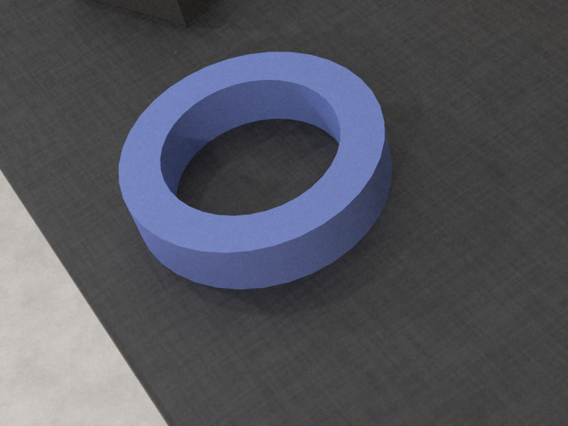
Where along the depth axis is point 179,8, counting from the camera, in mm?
Point 179,8 sits about 503 mm away.

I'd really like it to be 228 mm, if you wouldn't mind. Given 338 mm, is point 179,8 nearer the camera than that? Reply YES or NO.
NO

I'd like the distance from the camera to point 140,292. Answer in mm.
Point 140,292 sits about 408 mm away.

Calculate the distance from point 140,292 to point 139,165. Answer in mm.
Somewhere around 53 mm.

